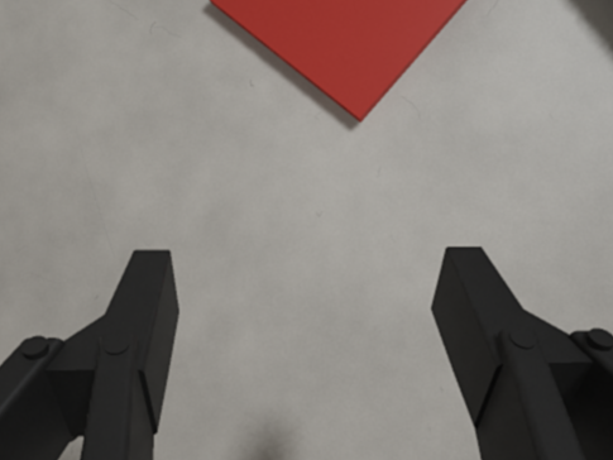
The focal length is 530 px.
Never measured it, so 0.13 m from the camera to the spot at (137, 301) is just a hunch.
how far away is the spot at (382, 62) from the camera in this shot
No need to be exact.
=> 0.24 m
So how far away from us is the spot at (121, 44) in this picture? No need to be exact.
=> 0.27 m
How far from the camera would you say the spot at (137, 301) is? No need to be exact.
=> 0.11 m
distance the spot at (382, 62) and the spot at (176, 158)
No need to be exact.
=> 0.11 m
